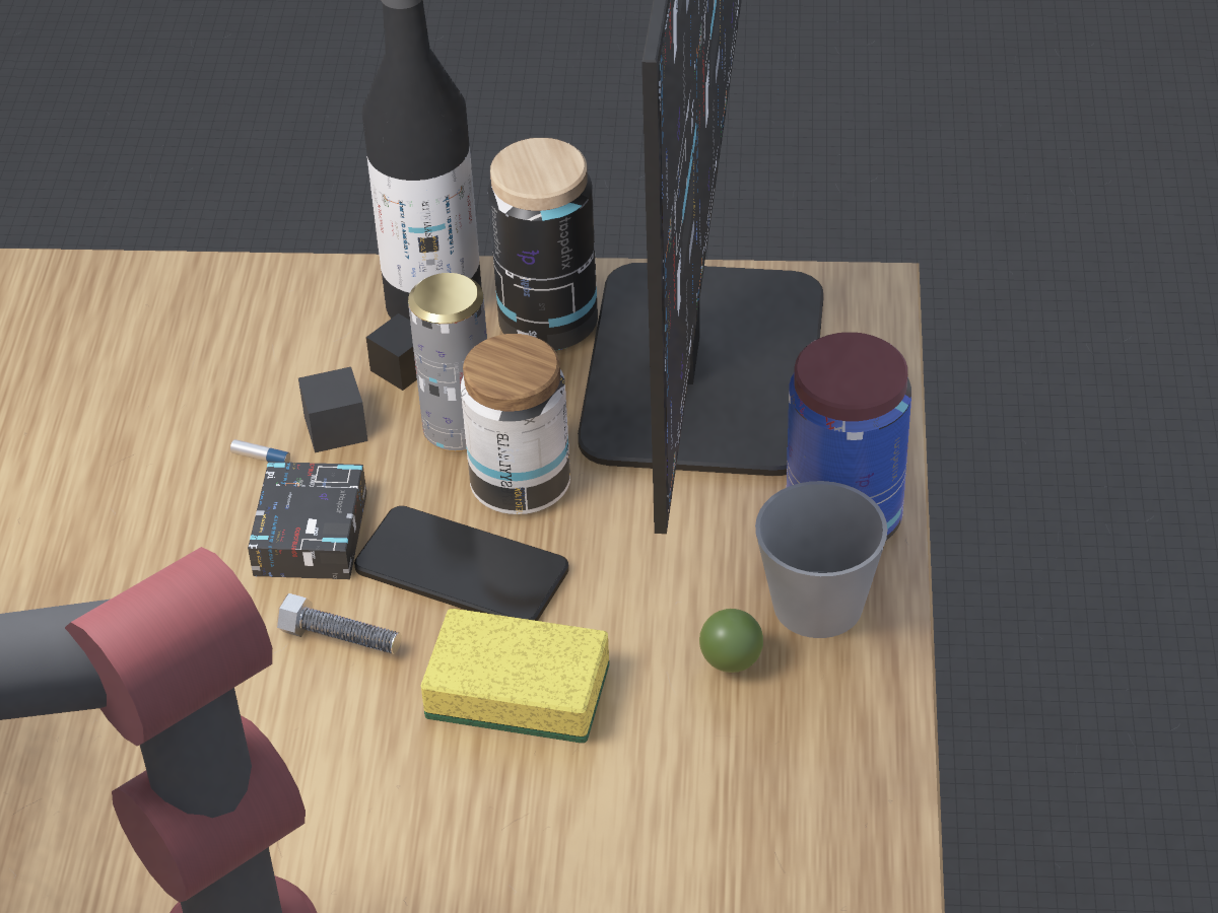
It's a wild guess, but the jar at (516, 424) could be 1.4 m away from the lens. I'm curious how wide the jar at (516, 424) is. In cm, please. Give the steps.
Distance ≈ 176.3 cm
Opposite edges: (465, 427), (566, 420)
Apparent size = √((566 - 465)² + (427 - 420)²) = 101 px
Focal length ≈ 2540 px
True size = distance × apparent size / focal length = 176.3 × 101 / 2540 = 7.0 cm
